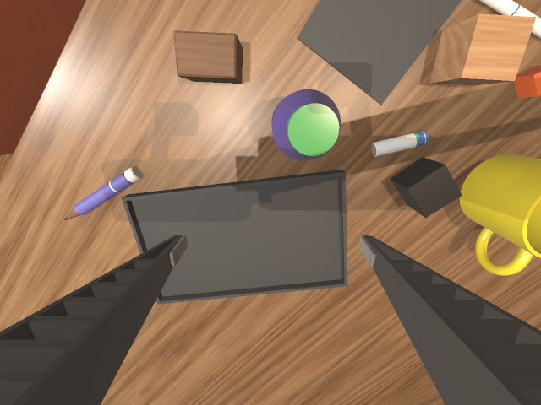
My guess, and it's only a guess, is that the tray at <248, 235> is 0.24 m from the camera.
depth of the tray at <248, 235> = 0.3 m
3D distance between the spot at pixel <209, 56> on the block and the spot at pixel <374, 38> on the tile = 0.15 m
